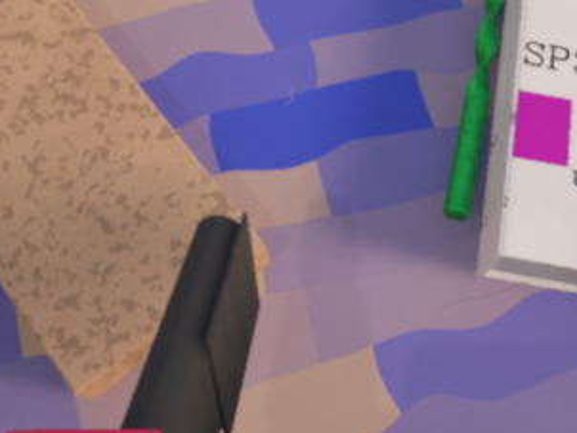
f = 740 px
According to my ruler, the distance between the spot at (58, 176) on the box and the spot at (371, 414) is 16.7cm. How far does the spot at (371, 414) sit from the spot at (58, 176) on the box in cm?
16.7cm.
